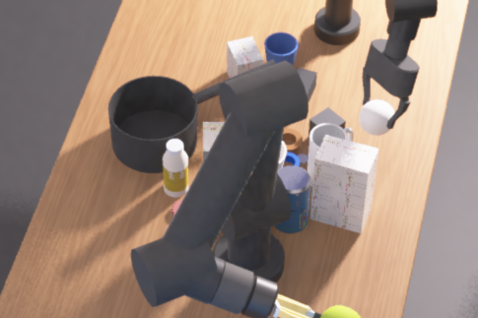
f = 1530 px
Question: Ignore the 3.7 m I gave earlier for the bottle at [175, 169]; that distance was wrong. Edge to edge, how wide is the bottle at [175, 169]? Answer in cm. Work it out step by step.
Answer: Distance ≈ 282.4 cm
Edge pixels: (163, 167), (187, 167)
Size in pixels = 187 − 163 = 24 px
Real size = distance × size in pixels / focal length = 282.4 × 24 / 1530 = 4.4 cm
